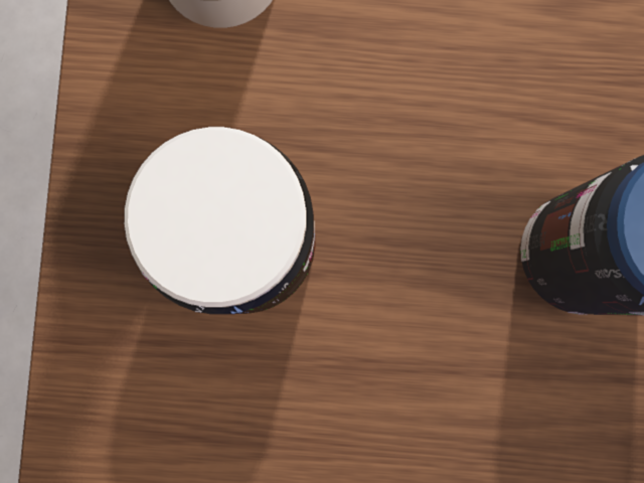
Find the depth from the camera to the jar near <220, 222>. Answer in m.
About 0.319m.

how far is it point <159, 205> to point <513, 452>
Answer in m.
About 0.258m.

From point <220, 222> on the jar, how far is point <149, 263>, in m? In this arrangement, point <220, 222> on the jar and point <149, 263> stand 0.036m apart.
0.036m.

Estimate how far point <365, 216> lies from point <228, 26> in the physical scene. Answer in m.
About 0.15m.

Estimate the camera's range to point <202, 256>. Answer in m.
About 0.327m.

